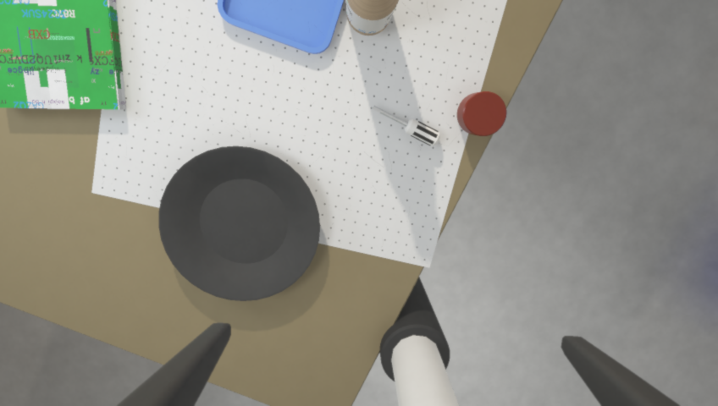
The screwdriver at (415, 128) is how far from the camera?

49.2 centimeters, roughly.

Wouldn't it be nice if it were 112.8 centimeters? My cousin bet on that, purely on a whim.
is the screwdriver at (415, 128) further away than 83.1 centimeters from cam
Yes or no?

no

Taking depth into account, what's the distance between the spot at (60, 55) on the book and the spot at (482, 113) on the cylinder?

It comes to 46.7 centimeters.

